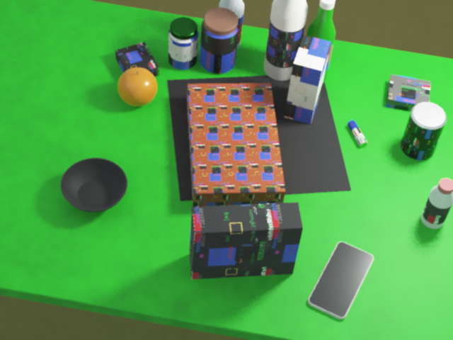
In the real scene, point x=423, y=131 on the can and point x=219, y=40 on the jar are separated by 0.47 metres, point to point.
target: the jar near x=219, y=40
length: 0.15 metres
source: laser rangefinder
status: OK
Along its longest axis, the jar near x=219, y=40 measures 0.15 metres.
